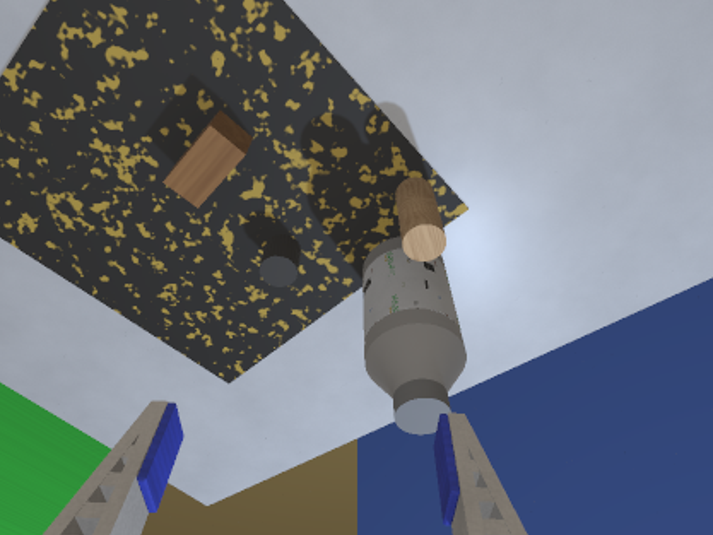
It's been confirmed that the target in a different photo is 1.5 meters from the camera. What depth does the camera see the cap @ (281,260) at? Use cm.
approx. 33.6 centimetres
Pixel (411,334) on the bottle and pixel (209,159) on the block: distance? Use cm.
approx. 15.3 centimetres
